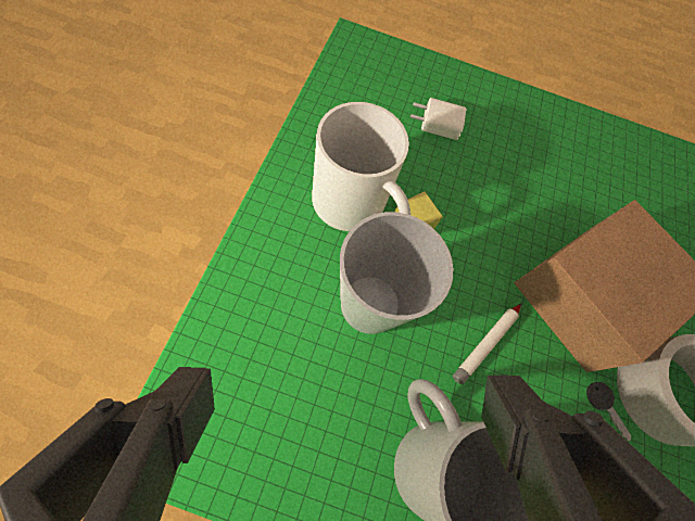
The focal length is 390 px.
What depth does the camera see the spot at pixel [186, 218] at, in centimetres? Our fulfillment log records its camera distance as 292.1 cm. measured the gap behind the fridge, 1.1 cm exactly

292.1 cm

